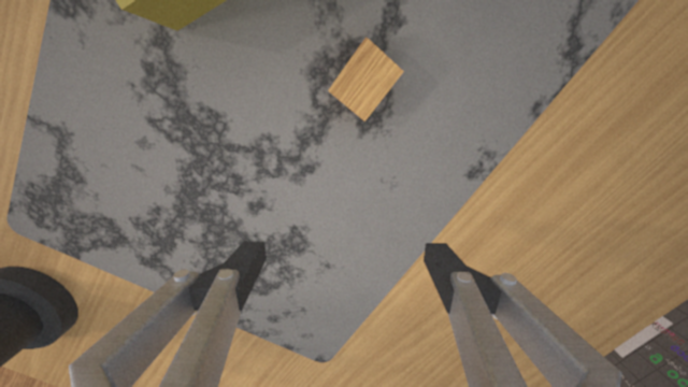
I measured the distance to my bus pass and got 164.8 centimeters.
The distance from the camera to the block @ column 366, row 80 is 18 centimeters.
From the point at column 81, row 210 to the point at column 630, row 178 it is 49 centimeters.
